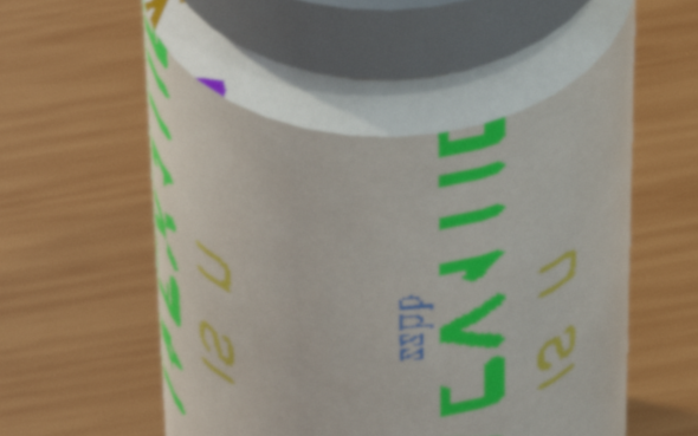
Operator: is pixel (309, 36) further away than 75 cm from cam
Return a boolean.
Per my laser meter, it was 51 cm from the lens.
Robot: False
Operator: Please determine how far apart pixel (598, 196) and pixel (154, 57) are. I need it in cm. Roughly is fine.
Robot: Straight line: 4 cm.
